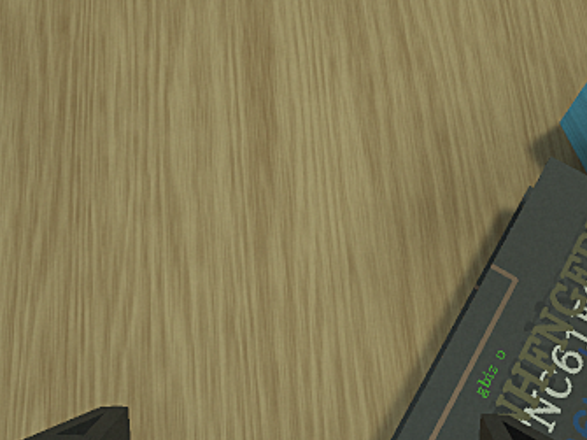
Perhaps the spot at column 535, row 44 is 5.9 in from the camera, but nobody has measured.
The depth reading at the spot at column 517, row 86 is 8 in.
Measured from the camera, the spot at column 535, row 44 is 8.2 in away.
